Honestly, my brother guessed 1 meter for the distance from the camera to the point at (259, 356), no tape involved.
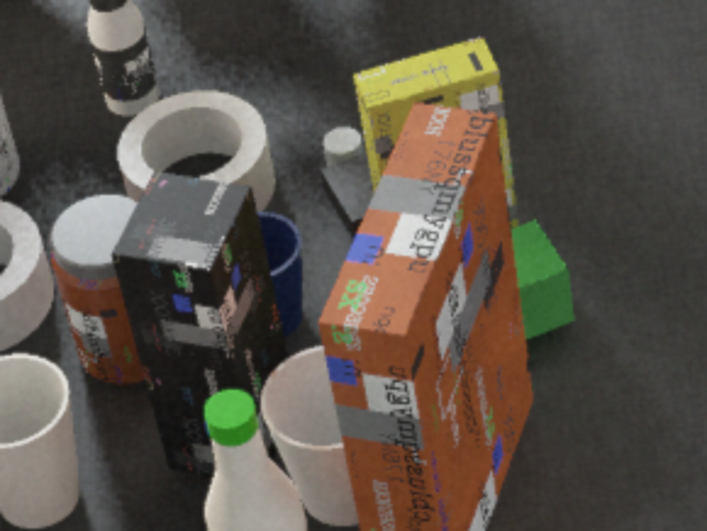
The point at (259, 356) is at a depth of 2 meters.
